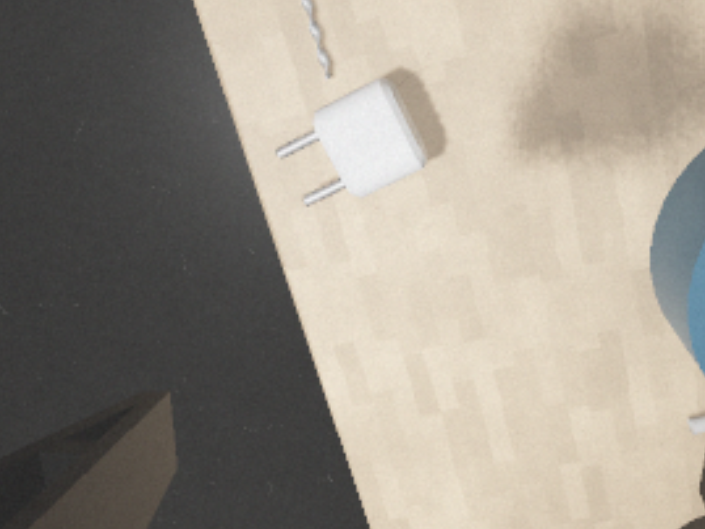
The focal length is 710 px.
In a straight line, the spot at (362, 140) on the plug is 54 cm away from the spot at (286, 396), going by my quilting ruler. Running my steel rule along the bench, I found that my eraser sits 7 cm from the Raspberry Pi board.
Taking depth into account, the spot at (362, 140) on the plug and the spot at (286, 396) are 54 cm apart.
